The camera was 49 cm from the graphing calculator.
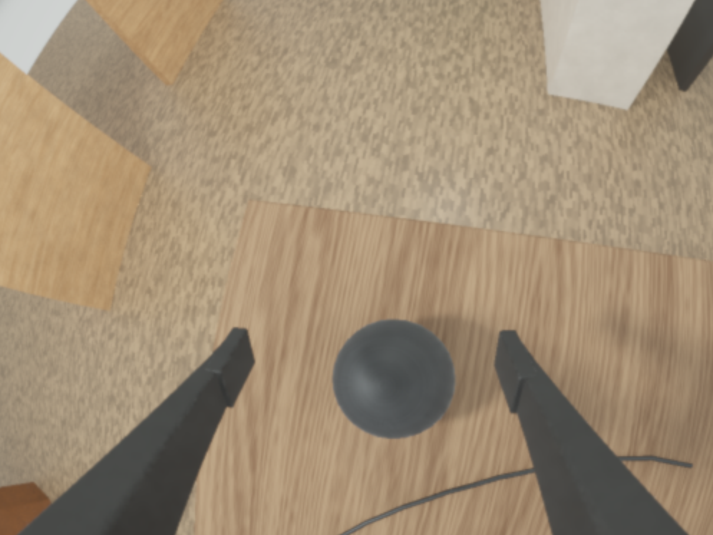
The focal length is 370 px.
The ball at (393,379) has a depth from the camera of 16.3 cm.
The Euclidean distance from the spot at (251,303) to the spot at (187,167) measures 140.2 cm.
